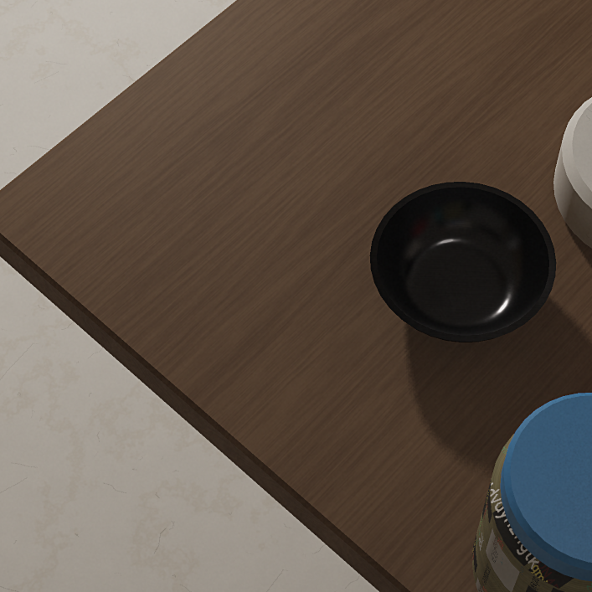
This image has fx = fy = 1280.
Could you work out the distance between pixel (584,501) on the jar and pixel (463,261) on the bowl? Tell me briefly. Straight line: 18.1 cm.
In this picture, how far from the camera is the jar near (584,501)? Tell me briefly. Depth: 42 cm.
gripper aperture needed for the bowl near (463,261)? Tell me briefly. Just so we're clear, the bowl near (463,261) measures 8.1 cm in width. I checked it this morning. 8.1 cm
